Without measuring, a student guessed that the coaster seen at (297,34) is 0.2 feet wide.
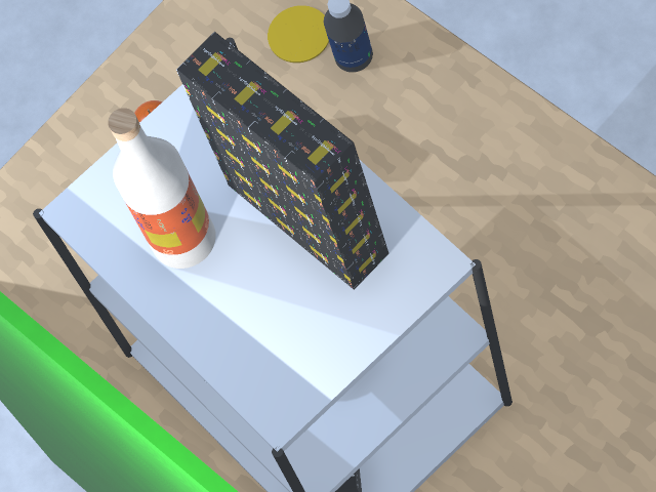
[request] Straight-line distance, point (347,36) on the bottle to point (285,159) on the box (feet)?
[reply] 2.7 feet
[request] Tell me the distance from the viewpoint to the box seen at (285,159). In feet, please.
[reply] 7.4 feet
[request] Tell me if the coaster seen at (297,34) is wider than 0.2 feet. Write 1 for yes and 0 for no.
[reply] 1
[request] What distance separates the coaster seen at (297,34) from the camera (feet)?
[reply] 10.4 feet
